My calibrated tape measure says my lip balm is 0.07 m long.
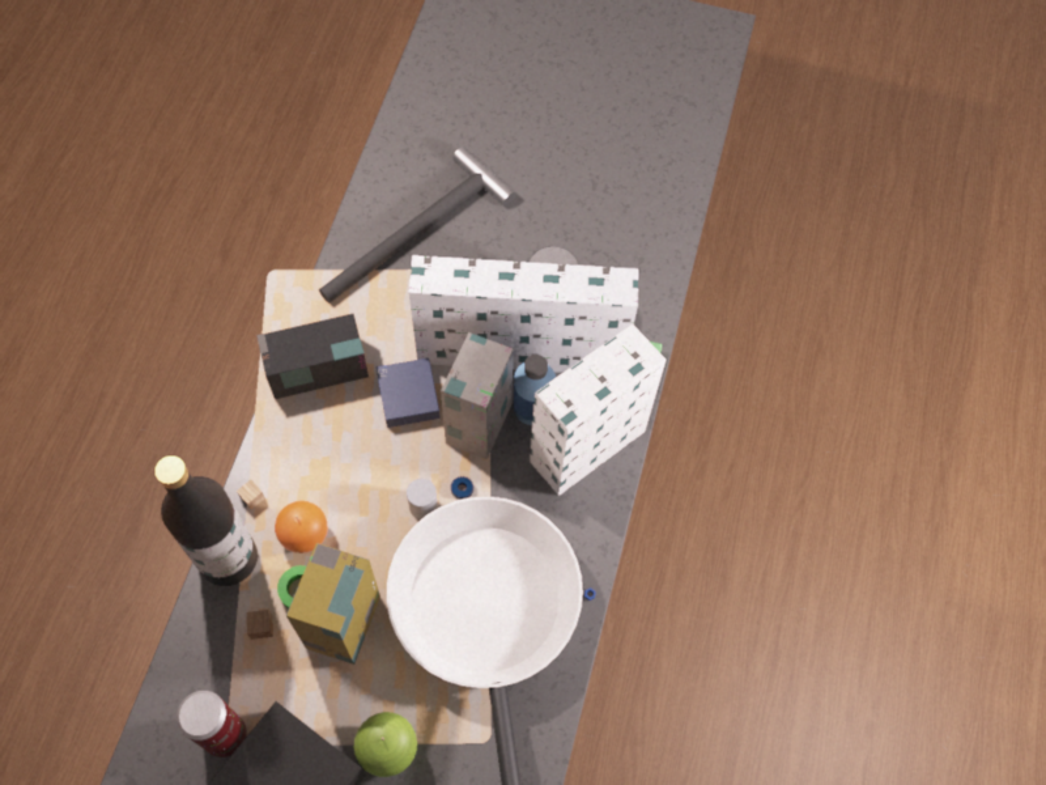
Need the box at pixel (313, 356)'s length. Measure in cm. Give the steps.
Distance from the camera: about 155.2 cm
Edges: (264, 367), (361, 345)
Size in the image = sqrt((361 - 264)^2 + (367 - 345)^2) = 99 px
Focal length: about 1180 px
Real size = distance from the camera * size in the image / focal length = 155.2 * 99 / 1180 = 13.0 cm
